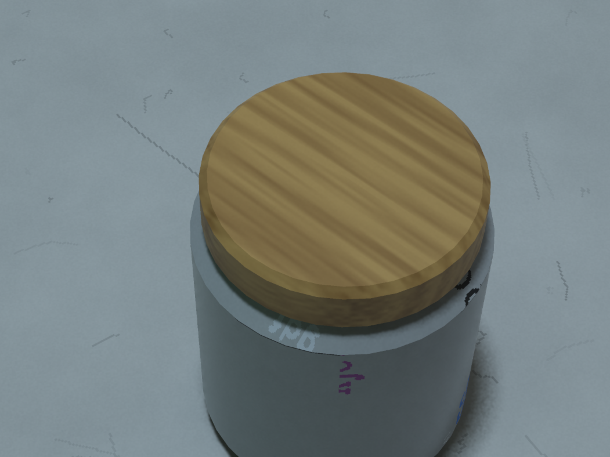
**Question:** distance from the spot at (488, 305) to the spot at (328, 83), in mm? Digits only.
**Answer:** 107

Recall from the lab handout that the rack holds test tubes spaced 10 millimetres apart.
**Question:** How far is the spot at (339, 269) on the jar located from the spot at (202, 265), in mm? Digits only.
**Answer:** 40

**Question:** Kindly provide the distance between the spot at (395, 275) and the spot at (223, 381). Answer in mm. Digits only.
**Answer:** 69

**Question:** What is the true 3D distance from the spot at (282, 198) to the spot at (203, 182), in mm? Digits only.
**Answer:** 19

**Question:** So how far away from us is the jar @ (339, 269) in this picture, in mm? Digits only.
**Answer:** 320

